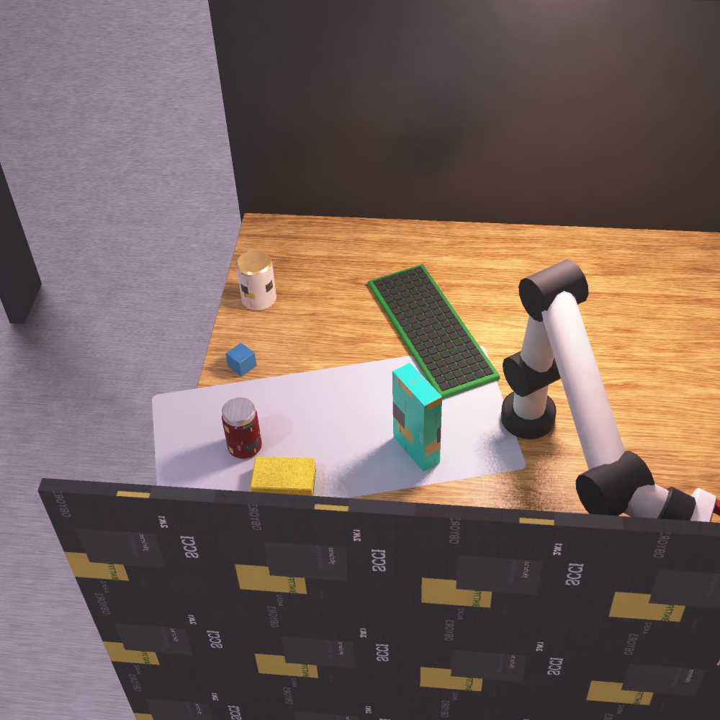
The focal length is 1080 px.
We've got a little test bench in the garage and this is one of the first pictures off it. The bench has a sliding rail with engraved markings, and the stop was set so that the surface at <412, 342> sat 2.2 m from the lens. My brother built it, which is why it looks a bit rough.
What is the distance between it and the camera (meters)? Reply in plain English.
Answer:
The depth of the surface at <412, 342> is 2.2 m.
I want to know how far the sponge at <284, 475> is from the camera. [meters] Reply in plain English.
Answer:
Seen from the camera, the sponge at <284, 475> lies at a depth of 2 m.
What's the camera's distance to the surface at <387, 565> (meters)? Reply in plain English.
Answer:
Along the camera's viewing axis, the surface at <387, 565> is 1.4 m out.
